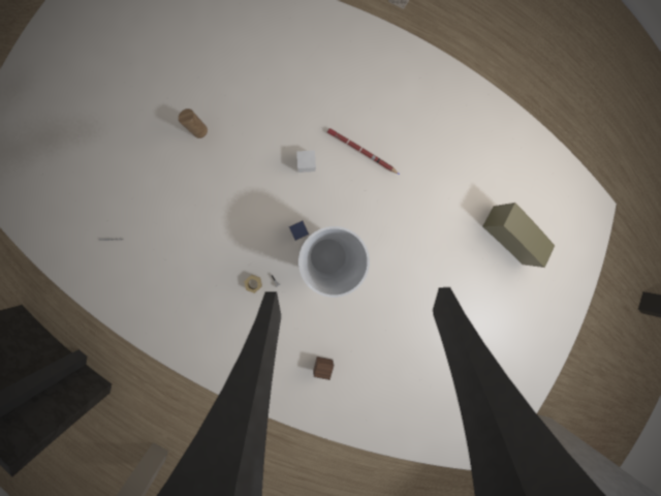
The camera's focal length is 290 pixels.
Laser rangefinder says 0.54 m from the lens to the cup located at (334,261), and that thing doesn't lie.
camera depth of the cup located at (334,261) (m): 0.54
